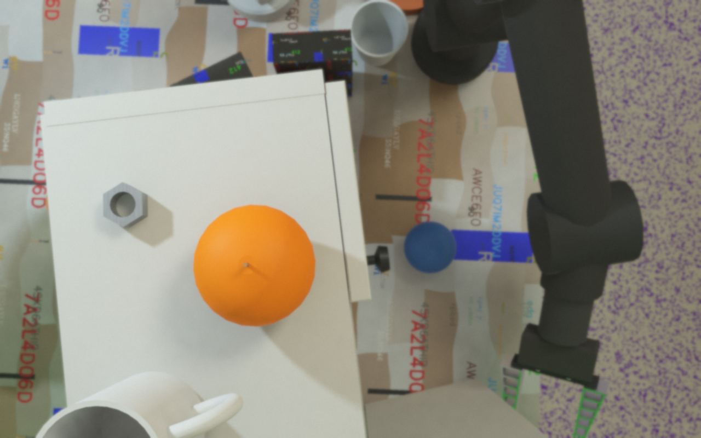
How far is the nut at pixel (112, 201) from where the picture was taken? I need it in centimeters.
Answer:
49.8 cm
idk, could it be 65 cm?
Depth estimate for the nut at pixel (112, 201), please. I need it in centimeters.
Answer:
49.8 cm
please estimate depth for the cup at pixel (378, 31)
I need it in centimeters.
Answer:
101.2 cm
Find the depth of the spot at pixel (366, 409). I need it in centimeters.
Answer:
94.2 cm
